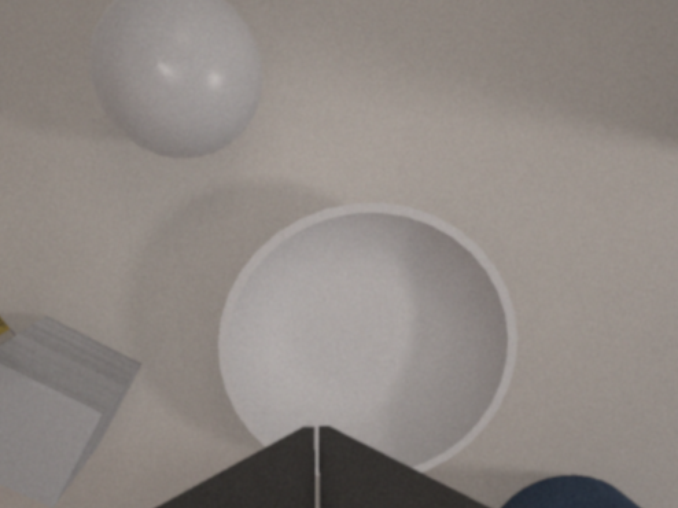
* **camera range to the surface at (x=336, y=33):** 6.6 in
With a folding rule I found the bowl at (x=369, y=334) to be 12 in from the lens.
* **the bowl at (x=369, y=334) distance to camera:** 12 in
